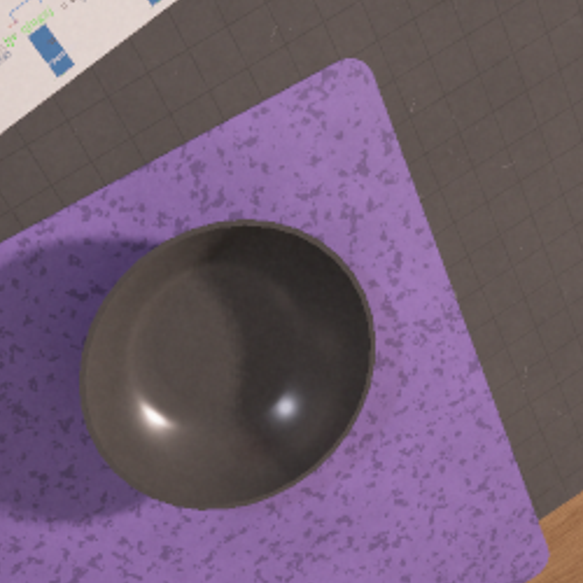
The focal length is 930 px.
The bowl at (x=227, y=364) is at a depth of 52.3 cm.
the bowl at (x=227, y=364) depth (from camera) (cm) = 52.3
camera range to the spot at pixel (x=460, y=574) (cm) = 64
